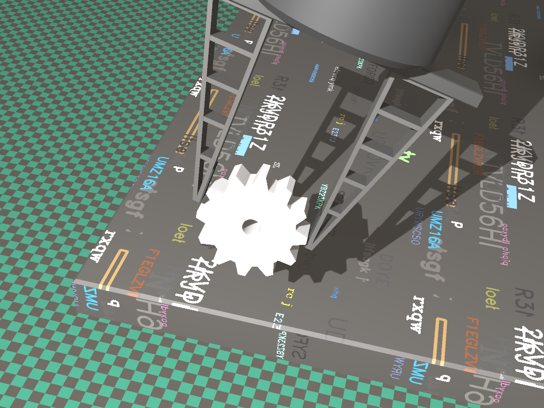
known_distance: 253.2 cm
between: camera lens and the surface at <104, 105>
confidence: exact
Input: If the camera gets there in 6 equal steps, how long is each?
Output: 42.2 cm
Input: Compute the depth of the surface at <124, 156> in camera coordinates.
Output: approx. 232.2 cm
